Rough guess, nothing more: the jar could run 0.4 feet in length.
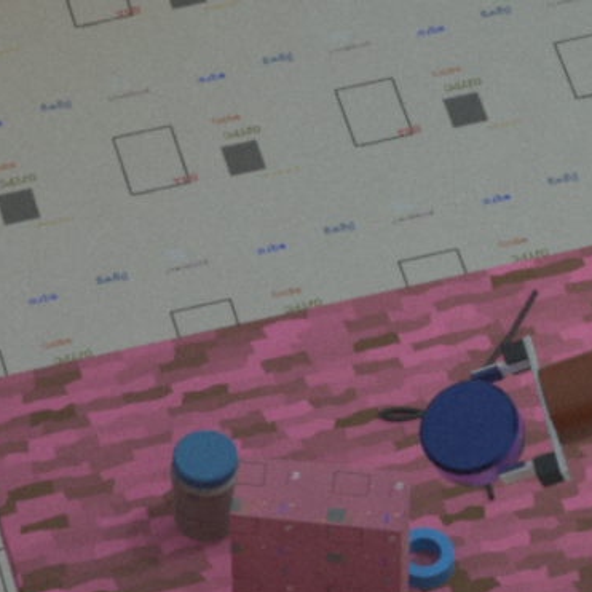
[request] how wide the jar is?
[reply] My estimate is 0.2 feet.
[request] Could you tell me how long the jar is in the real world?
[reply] 0.3 feet, roughly.
